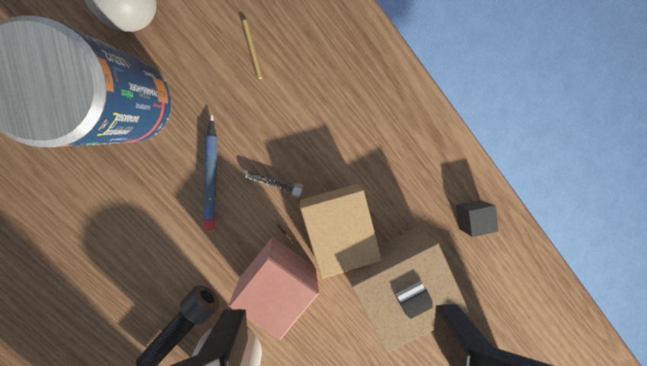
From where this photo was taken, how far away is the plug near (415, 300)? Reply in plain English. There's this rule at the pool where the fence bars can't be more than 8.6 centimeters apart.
Measured from the camera, the plug near (415, 300) is 28.1 centimeters away.

